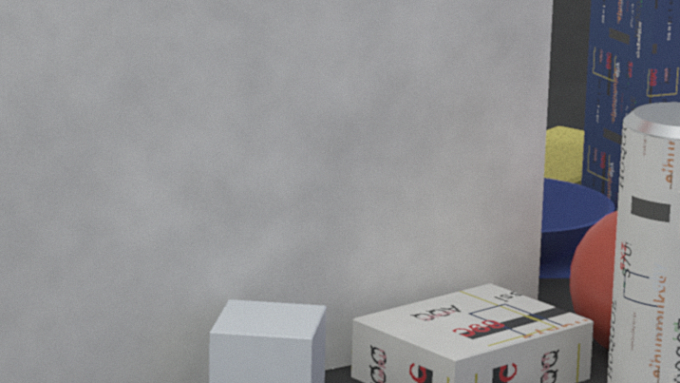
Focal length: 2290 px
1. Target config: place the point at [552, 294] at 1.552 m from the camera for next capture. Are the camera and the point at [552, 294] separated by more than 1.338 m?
no
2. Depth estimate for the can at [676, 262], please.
about 0.963 m
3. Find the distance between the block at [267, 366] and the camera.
about 0.965 m
